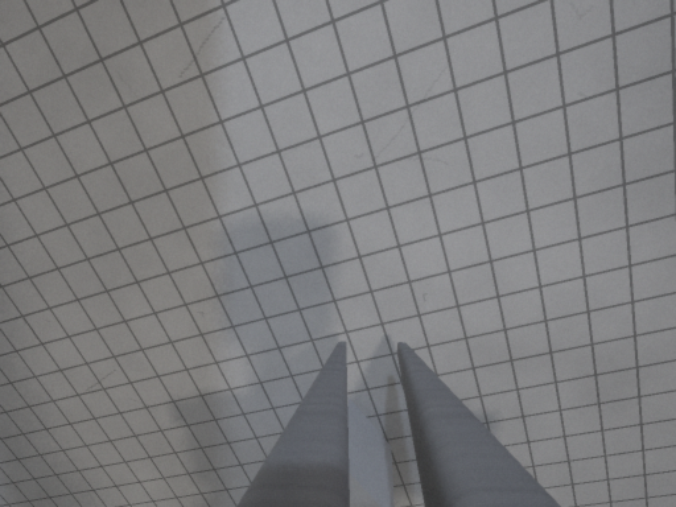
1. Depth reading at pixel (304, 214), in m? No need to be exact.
0.12
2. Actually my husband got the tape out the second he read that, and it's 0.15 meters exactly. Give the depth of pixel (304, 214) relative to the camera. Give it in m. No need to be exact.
0.15
